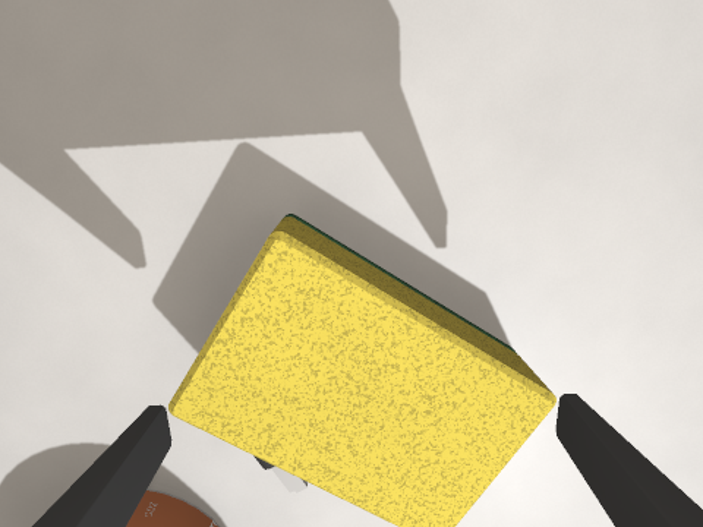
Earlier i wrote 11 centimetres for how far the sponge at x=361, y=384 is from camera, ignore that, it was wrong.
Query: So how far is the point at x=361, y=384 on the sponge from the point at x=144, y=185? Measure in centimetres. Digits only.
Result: 9.8
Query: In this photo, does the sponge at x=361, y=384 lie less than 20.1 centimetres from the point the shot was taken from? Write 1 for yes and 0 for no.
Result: 1
